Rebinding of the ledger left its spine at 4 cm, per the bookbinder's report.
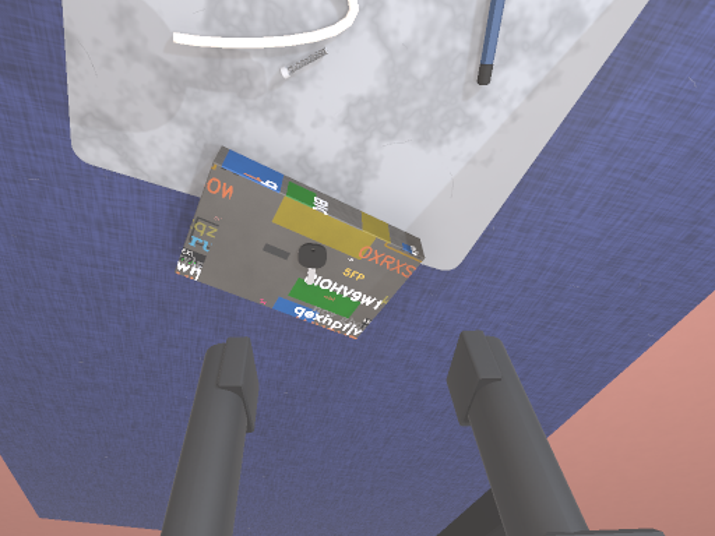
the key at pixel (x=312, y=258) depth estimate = 36 cm.
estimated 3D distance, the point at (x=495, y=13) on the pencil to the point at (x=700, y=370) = 206 cm.
